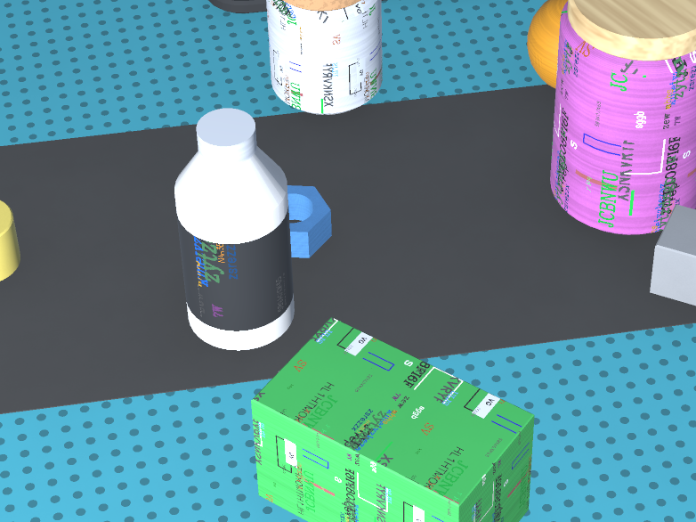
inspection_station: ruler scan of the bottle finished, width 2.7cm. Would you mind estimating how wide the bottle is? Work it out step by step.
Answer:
Physical size ≈ 2.7 cm (from the question)
So the width is 2.7 cm.
